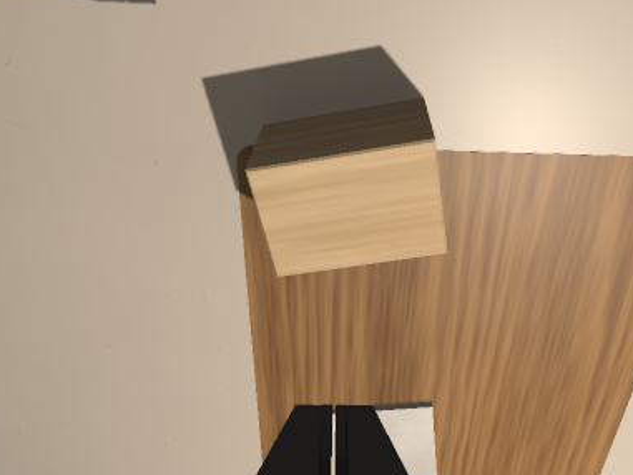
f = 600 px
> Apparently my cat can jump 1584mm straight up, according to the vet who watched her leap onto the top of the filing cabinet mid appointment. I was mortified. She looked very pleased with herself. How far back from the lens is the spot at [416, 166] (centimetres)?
20.2 centimeters.
